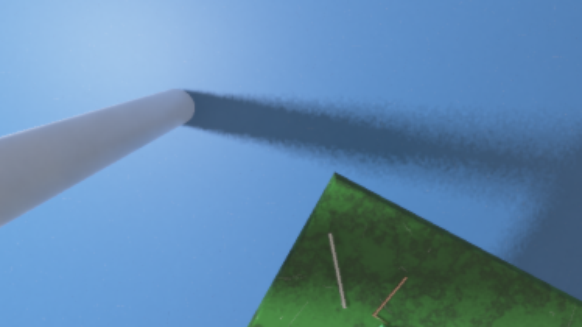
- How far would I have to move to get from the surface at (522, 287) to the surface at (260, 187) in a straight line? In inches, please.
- About 35 inches.
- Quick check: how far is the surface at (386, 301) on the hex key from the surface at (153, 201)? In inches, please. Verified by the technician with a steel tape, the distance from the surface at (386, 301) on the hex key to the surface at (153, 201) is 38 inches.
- 38 inches.
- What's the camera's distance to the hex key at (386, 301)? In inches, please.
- About 19 inches.
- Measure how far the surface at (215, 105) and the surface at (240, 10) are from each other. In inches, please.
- About 10 inches.
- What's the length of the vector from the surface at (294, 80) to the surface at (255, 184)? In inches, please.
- About 12 inches.
